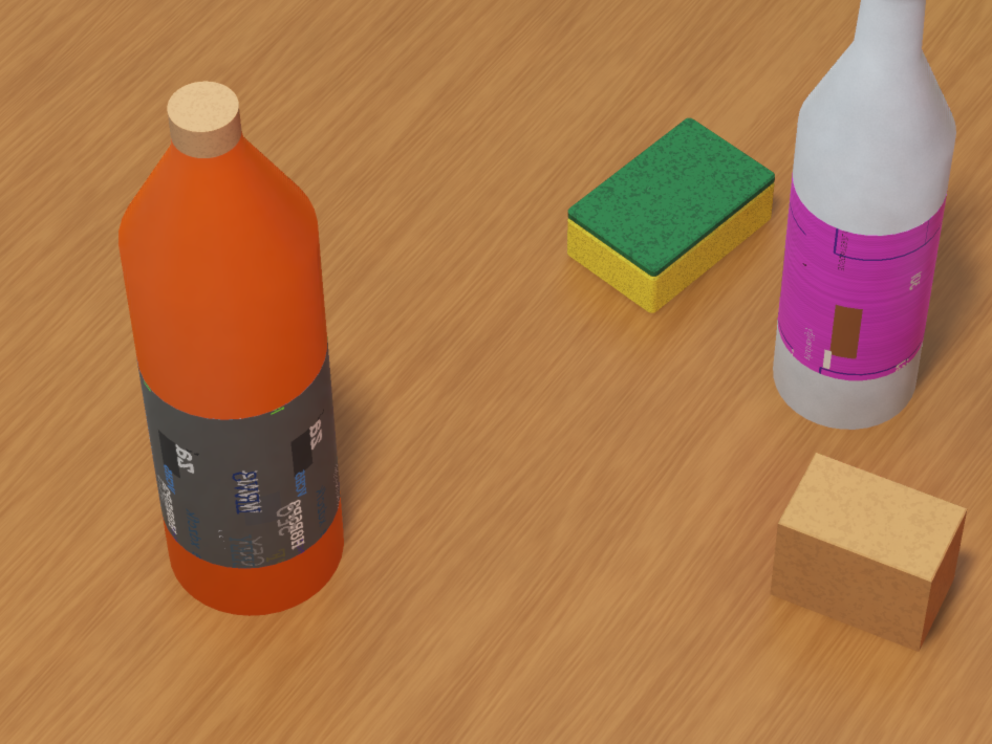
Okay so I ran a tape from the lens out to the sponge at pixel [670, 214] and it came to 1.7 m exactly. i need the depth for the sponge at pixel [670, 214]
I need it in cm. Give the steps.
Distance ~ 170.0 cm (as stated)
There's nothing to calculate: the depth is 170.0 cm.
